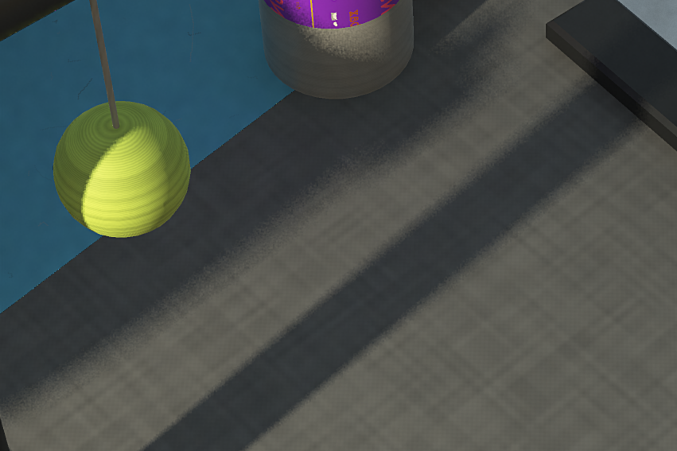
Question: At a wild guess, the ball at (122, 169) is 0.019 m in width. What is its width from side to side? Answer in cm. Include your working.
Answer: Depth ≈ 70.3 cm
Edges: (54, 178), (189, 159)
Span in pixels = sqrt((189 - 54)^2 + (178 - 159)^2) = 136 px
Focal length ≈ 2440 px
Actual span = depth * span in pixels / focal length = 70.3 * 136 / 2440 = 3.9 cm
